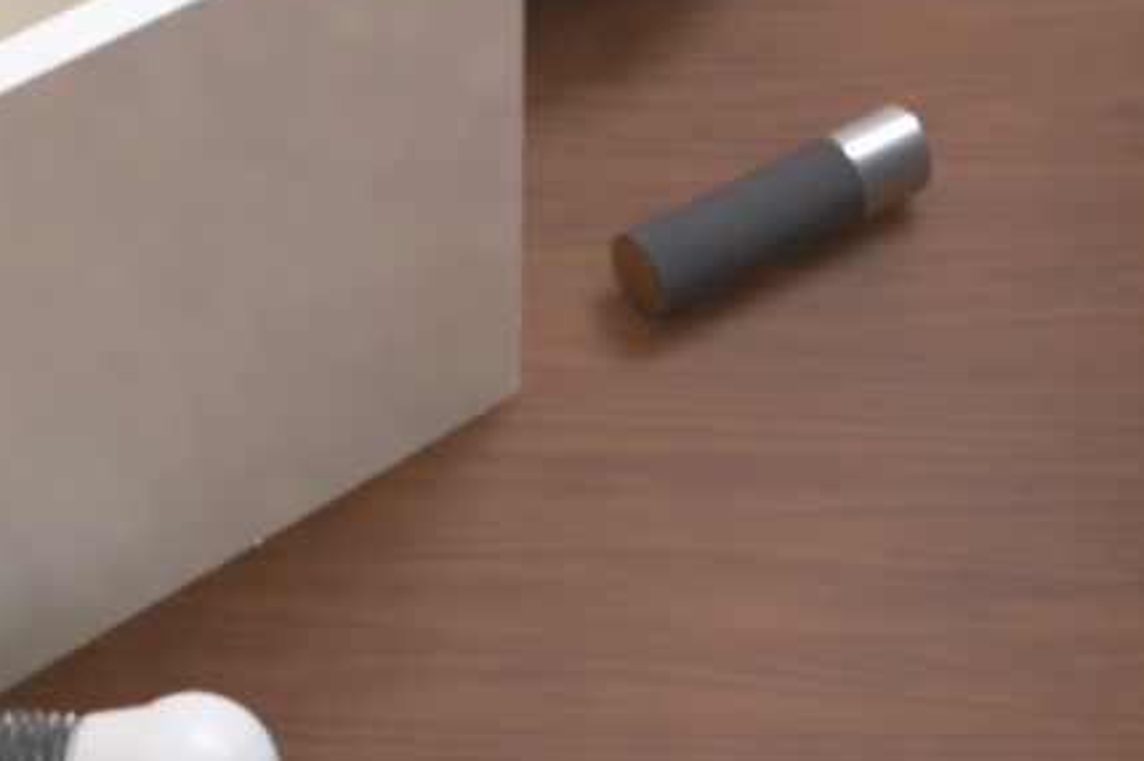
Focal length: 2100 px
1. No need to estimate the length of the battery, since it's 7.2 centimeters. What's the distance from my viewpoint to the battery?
42.9 centimeters
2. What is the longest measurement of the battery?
7.2 centimeters
